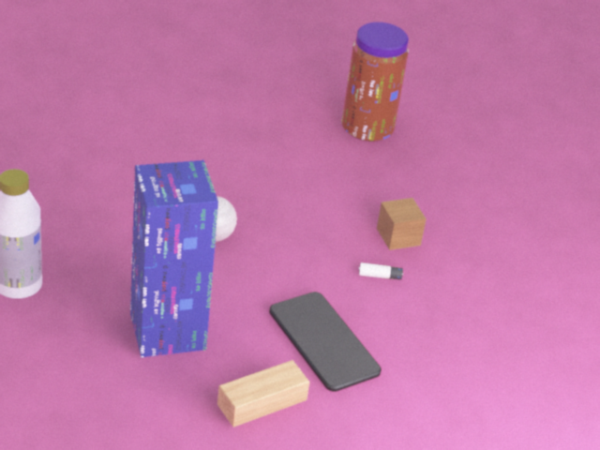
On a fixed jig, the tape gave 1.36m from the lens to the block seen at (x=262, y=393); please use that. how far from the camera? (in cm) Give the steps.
Distance = 136.0 cm (as stated)
Answer: 136.0 cm
